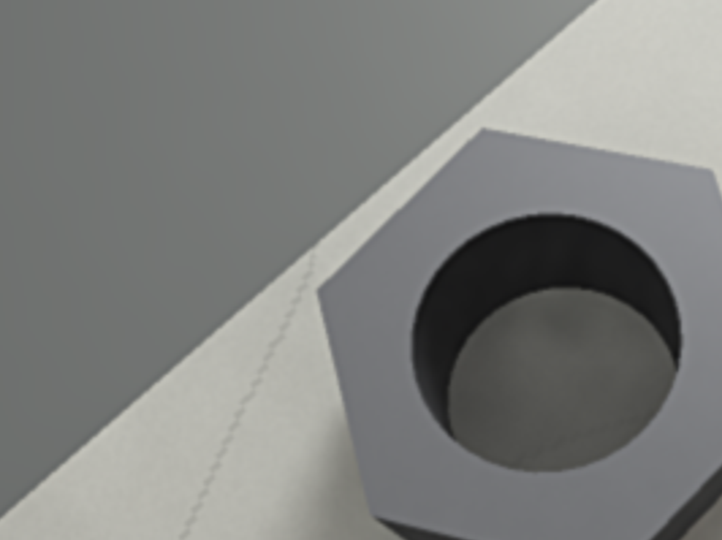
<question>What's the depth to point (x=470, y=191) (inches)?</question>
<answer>5 inches</answer>
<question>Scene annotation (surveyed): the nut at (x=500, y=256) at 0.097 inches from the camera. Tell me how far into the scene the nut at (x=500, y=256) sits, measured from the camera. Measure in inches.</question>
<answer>That 0.097 inches doesn't fit this picture. I'd estimate 5 inches.</answer>
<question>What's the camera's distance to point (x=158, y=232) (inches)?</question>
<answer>6 inches</answer>
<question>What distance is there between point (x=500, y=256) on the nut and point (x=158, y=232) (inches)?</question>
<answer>2 inches</answer>
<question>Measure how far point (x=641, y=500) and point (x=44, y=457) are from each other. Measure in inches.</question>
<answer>3 inches</answer>
